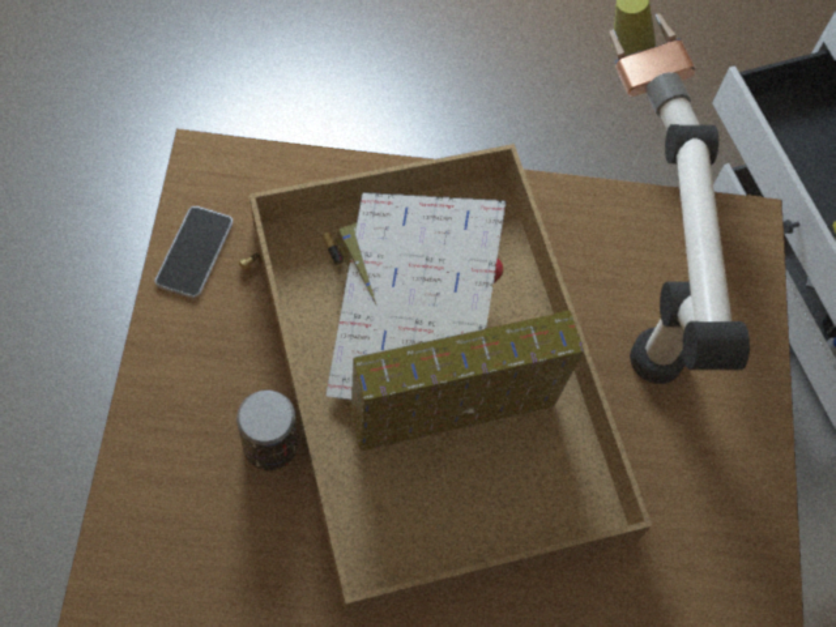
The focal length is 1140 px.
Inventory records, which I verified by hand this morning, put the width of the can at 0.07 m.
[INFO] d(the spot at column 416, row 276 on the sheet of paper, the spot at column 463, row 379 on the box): 0.24 m
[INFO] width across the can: 0.07 m
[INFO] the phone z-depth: 1.65 m
